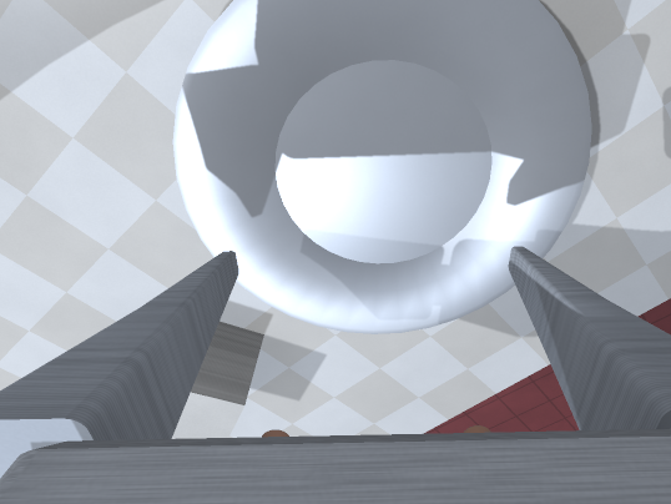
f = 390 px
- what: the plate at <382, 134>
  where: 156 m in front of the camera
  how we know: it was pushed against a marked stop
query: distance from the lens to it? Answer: About 156mm, going by the photo. Is 156 m a typo?
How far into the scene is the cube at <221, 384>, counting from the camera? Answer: 196mm.
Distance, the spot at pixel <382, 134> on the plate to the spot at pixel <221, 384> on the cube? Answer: 138mm.
